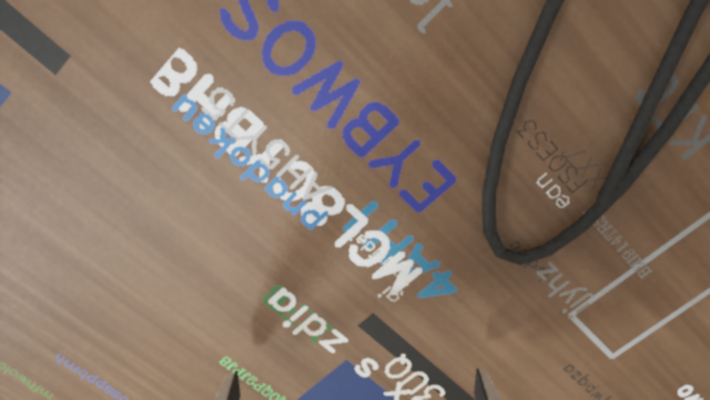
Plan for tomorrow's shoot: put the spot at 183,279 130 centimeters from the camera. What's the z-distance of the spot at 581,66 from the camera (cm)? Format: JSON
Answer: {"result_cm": 13}
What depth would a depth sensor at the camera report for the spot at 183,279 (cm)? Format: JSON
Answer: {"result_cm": 15.2}
